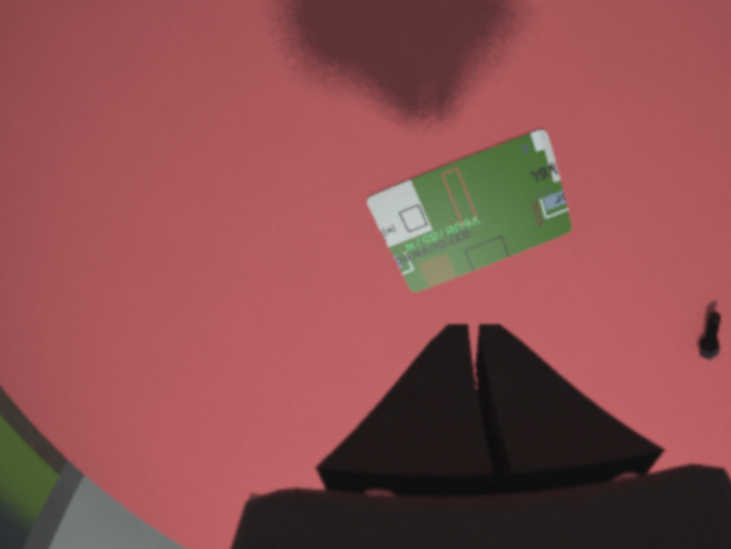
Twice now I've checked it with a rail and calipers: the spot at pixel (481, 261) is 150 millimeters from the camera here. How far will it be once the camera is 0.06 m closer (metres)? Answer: 0.09 m
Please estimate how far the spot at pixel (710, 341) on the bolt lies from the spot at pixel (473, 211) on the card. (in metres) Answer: About 0.173 m
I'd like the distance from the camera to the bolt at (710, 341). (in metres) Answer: About 0.155 m
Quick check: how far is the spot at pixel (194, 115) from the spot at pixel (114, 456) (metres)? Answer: About 0.333 m
